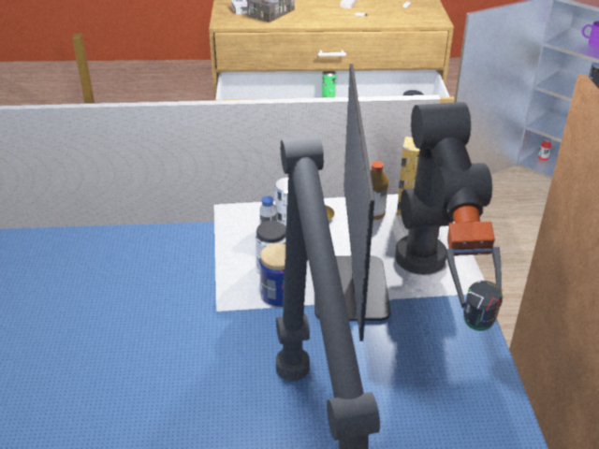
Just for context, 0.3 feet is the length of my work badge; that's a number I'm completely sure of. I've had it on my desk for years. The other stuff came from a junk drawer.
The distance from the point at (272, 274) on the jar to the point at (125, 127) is 2.6 feet.
